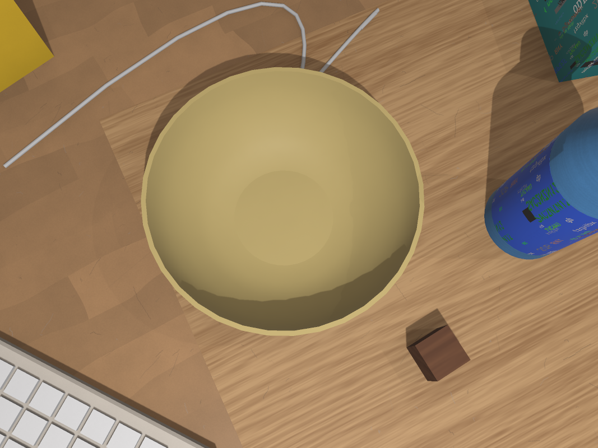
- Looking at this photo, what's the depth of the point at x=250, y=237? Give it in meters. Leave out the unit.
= 0.396
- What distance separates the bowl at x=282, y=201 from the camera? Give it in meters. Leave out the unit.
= 0.404
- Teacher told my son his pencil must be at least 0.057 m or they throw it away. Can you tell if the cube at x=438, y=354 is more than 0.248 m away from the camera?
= yes
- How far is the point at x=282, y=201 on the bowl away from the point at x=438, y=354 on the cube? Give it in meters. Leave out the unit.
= 0.152
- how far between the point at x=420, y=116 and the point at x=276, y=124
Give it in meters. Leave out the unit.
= 0.116
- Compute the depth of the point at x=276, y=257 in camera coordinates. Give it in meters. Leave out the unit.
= 0.392
